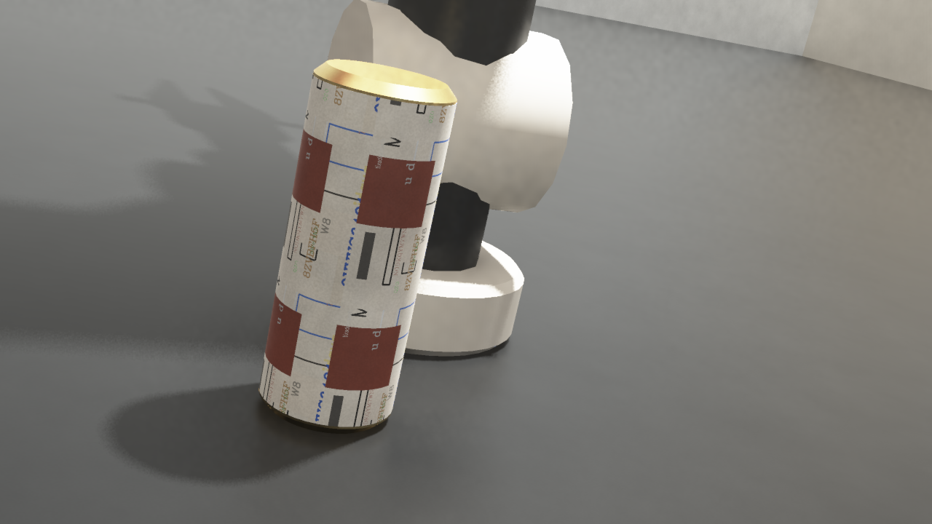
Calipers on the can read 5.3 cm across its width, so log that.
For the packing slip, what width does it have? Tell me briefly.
5.3 cm
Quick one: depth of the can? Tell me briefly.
Depth: 40.5 cm.
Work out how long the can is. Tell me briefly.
It's 14.2 cm long.
